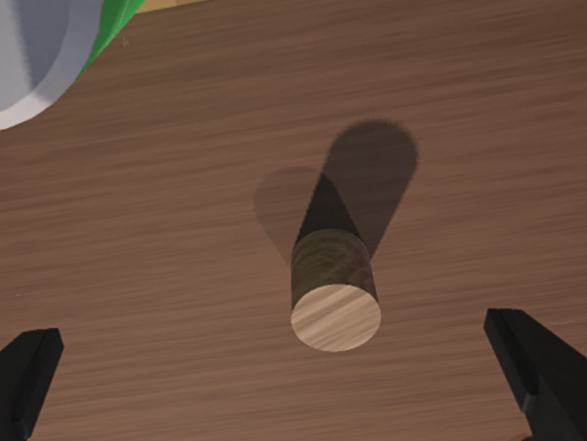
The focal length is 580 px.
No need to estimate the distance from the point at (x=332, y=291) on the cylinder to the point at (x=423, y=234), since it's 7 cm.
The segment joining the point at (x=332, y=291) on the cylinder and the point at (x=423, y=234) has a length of 7 cm.
